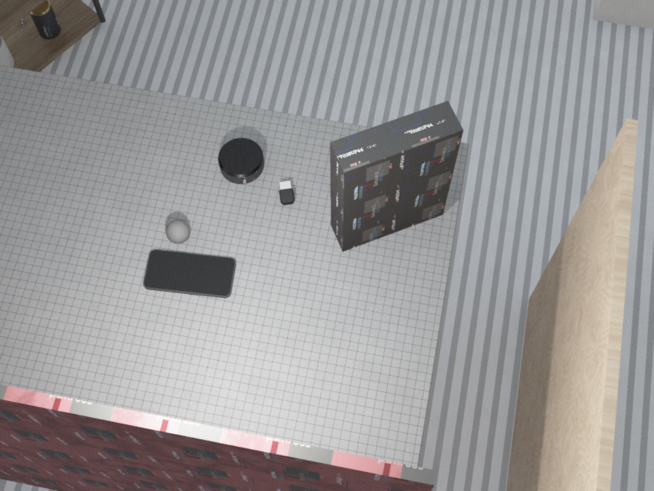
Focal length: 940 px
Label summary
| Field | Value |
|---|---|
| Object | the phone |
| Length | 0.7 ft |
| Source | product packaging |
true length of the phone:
0.7 ft
